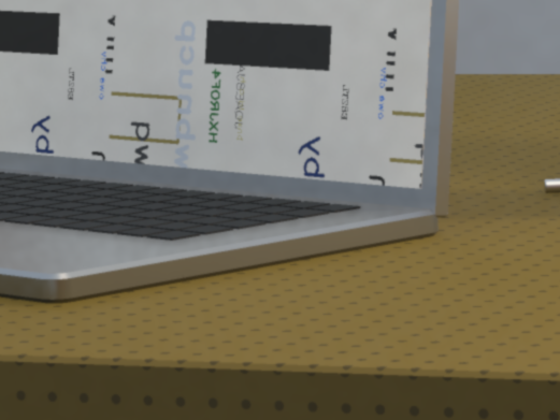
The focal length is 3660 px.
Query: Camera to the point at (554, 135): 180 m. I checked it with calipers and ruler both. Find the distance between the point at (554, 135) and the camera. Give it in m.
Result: Roughly 1.96 m. The 180 m figure must have the wrong number or unit.
